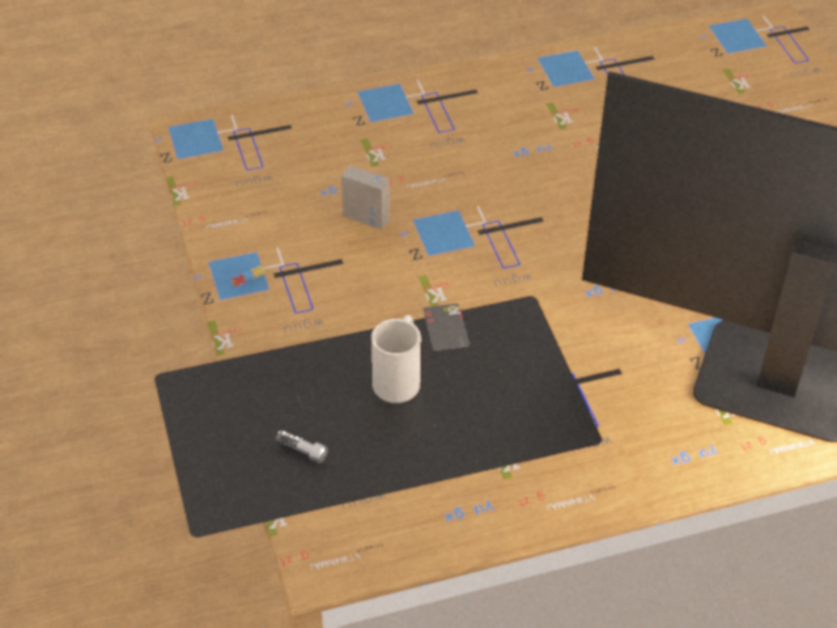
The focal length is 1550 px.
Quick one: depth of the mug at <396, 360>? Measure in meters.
2.1
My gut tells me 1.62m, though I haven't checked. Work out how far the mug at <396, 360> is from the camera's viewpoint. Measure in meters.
2.1
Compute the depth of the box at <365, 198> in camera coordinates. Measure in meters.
2.37
